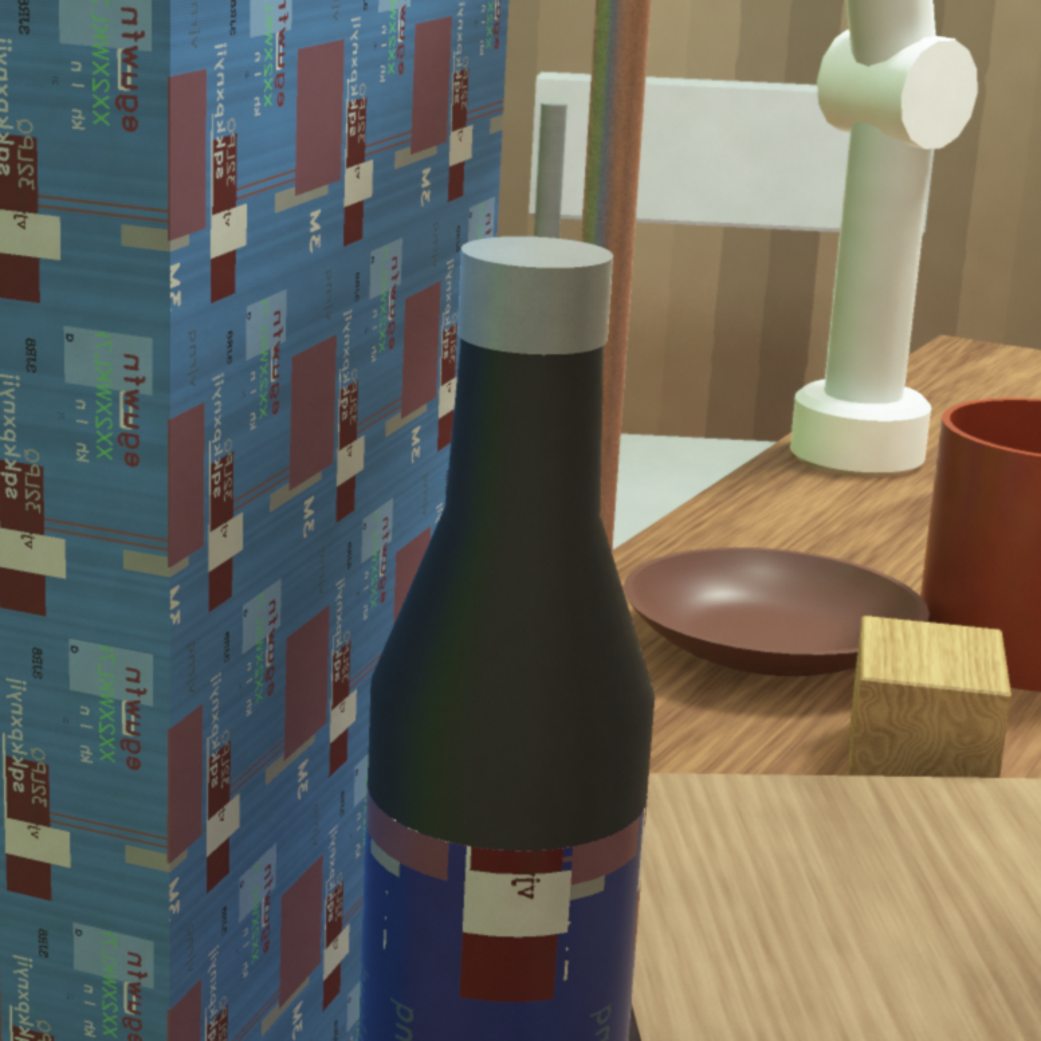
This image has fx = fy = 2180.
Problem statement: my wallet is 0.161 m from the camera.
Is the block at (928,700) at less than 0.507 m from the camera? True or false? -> False.
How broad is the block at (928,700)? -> 0.05 m.
